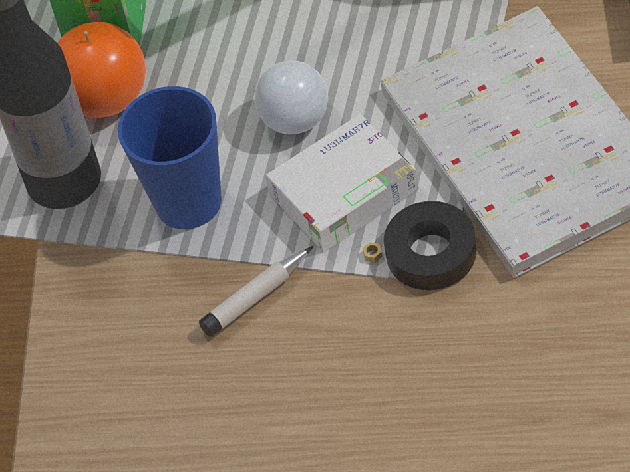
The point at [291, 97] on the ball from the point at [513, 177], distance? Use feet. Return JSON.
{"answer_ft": 0.6}

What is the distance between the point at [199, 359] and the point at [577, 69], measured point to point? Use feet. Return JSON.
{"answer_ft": 1.2}

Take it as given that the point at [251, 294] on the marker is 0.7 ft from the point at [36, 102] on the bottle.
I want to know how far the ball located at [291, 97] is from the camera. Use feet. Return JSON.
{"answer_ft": 5.9}

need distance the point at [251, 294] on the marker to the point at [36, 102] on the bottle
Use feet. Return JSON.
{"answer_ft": 0.7}

